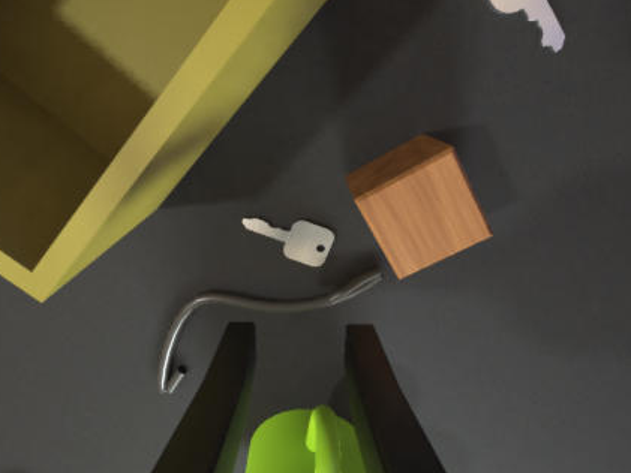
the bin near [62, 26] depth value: 125mm
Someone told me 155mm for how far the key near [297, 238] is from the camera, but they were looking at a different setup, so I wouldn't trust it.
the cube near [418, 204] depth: 124mm
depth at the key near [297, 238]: 163mm
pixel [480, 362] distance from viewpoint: 196mm
